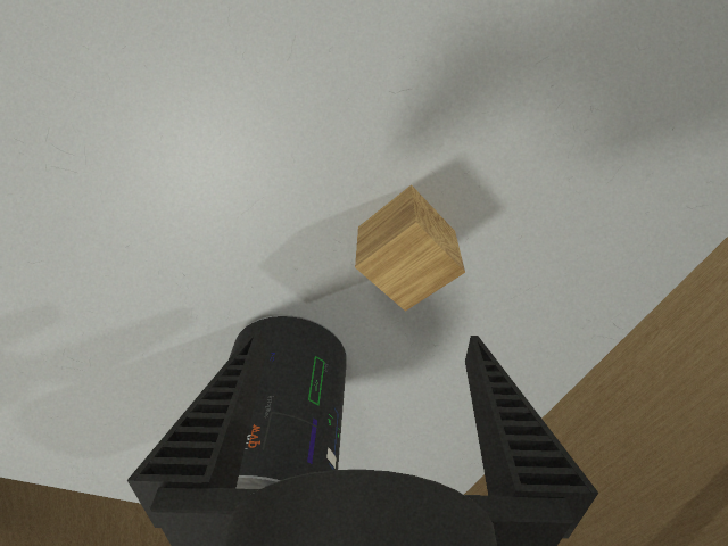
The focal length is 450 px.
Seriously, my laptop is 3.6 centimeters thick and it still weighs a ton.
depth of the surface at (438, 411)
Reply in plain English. About 33.2 centimeters.
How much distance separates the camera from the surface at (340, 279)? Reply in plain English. That's 25.9 centimeters.
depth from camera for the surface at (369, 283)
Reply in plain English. I'd estimate 26.1 centimeters.
